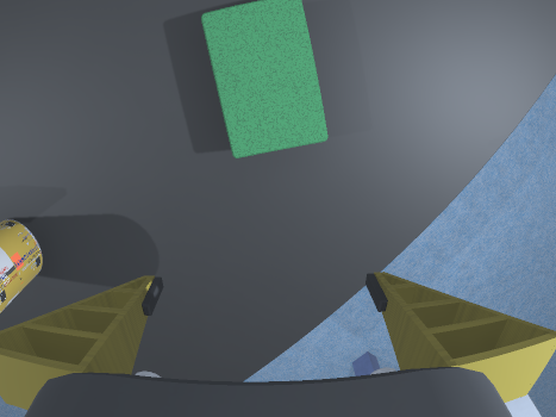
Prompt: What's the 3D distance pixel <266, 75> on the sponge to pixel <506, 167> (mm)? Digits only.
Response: 1370

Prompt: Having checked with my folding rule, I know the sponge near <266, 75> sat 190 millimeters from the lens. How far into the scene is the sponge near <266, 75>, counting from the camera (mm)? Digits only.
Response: 190

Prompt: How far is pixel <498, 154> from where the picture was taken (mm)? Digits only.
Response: 1123

